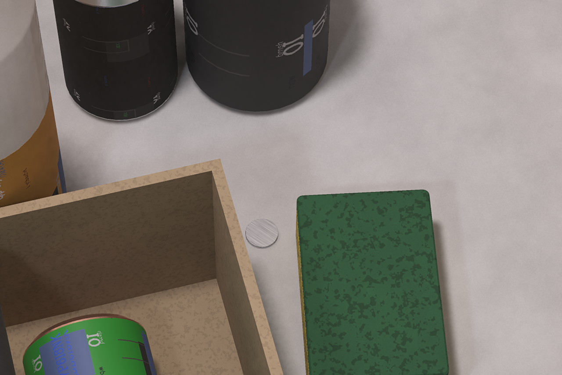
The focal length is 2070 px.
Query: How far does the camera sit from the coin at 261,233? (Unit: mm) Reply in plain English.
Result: 1155mm from the camera.
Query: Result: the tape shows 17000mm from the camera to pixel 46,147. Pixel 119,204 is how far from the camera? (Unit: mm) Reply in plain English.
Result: Close to 1043mm.
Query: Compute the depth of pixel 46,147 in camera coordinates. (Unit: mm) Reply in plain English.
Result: It looks closer to 1033mm, so I'd double-check that 17000mm.
